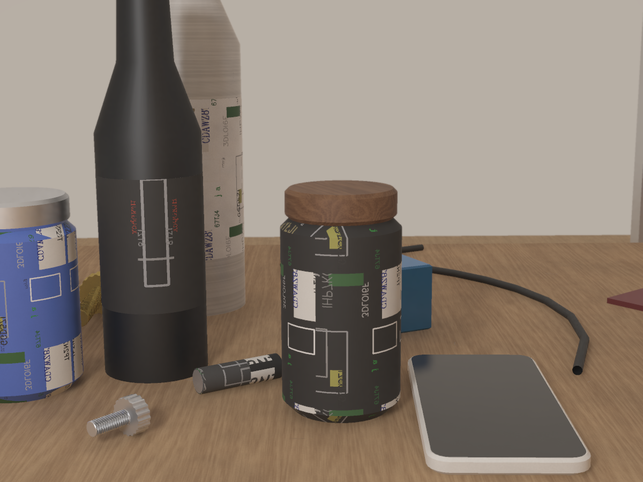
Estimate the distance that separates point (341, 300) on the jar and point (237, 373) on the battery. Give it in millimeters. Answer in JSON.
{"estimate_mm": 96}
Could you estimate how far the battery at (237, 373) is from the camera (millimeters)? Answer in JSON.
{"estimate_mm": 550}
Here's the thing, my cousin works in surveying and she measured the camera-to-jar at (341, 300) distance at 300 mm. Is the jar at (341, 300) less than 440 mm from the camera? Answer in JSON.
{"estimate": true}
